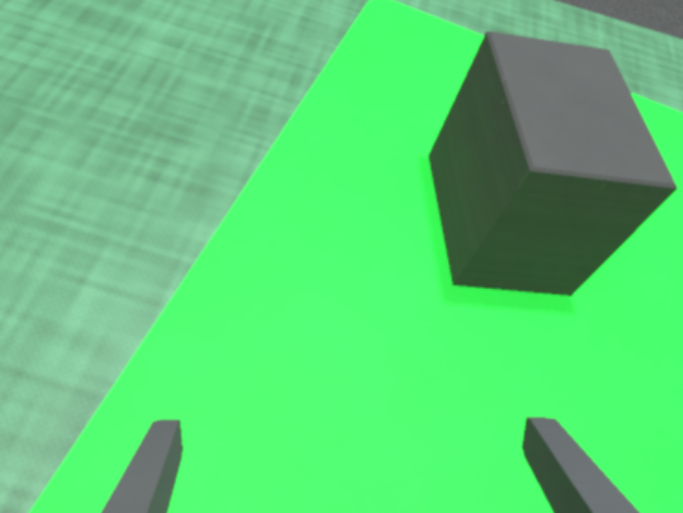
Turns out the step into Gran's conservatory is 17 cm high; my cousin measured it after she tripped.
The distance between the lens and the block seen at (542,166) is 18.6 cm.
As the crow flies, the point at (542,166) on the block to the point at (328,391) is 9.5 cm.
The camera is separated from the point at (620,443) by 20.9 cm.
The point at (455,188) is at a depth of 24 cm.
